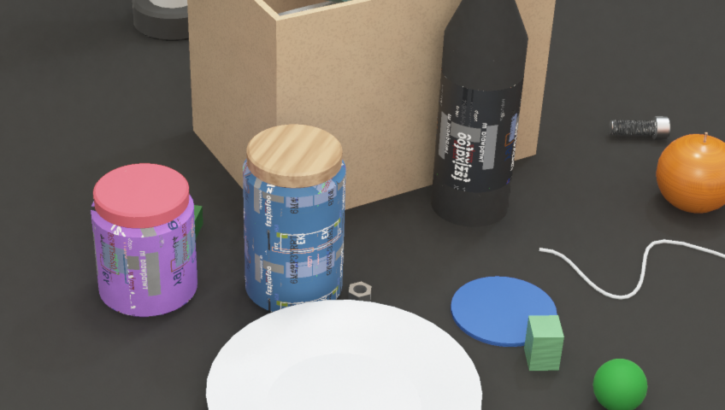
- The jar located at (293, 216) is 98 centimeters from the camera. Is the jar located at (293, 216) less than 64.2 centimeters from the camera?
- no
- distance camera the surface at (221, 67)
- 115.4 centimeters from the camera.
